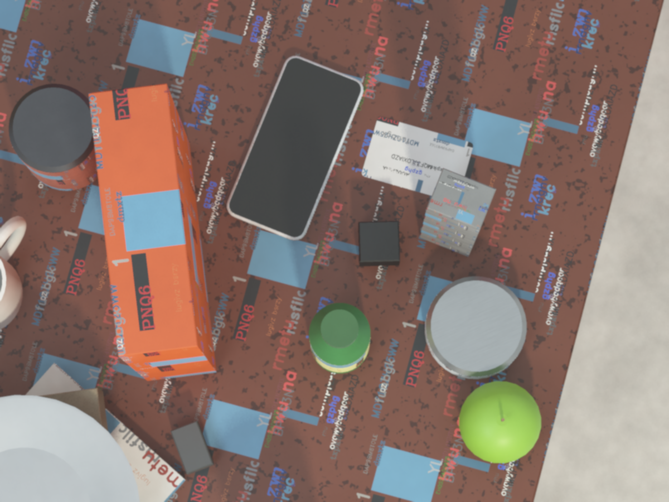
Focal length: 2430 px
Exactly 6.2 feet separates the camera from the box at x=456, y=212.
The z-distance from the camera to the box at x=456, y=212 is 6.2 feet.
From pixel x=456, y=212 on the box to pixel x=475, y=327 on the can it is 0.6 feet.
